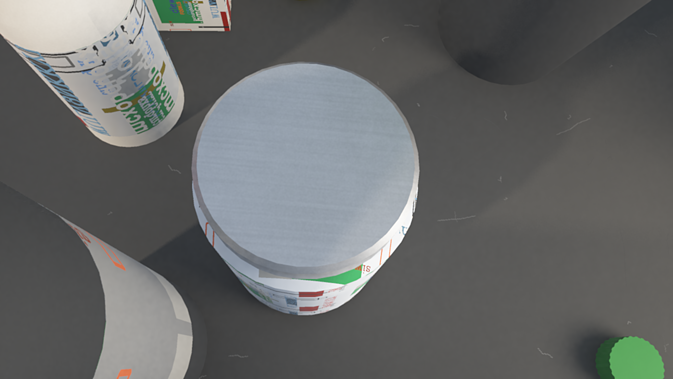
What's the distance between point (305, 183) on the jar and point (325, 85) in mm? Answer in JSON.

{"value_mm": 37}

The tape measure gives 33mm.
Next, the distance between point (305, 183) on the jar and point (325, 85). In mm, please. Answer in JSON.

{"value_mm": 33}

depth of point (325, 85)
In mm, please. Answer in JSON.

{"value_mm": 160}

